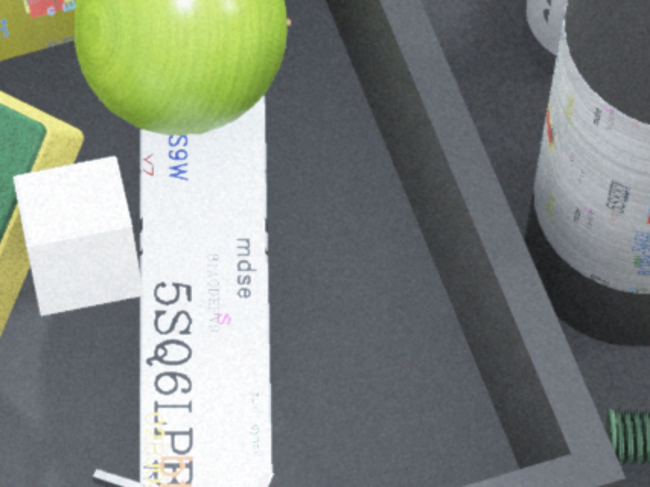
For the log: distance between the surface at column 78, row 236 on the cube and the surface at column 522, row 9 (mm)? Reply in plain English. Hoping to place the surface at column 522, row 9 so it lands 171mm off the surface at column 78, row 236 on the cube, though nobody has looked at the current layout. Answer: Estimated: 239mm.
